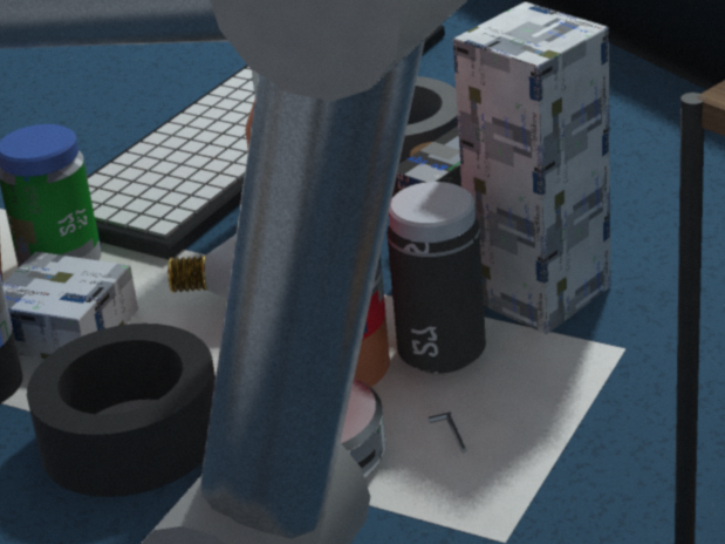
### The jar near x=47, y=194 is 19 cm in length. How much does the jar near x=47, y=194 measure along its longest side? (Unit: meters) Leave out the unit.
0.19

